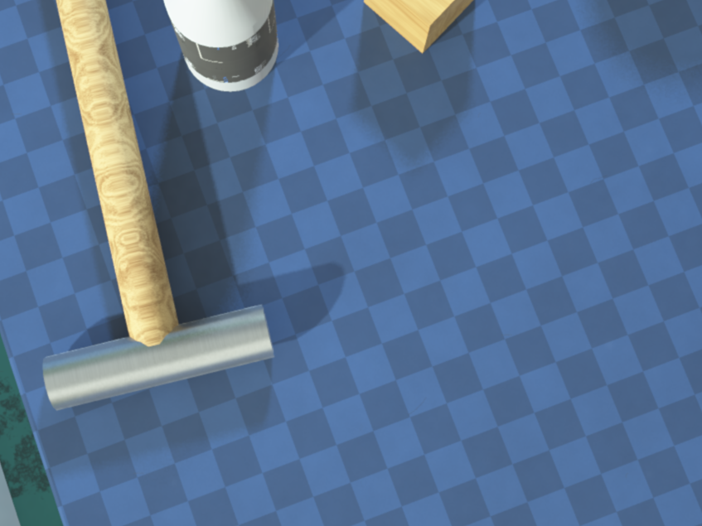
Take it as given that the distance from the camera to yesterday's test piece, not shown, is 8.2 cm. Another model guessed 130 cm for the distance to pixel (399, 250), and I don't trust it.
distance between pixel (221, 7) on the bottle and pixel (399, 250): 15.9 cm
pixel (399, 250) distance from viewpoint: 58.5 cm
